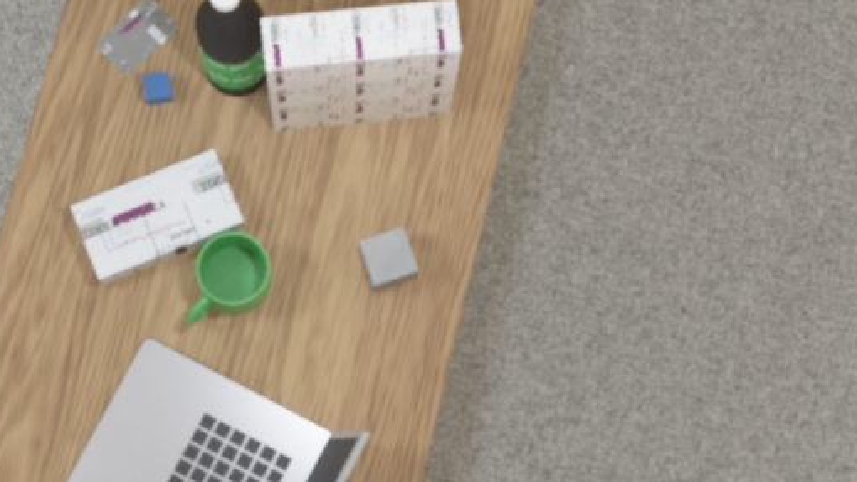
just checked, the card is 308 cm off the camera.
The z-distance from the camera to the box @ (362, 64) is 275 cm.
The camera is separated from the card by 308 cm.
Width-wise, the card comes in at 6 cm.
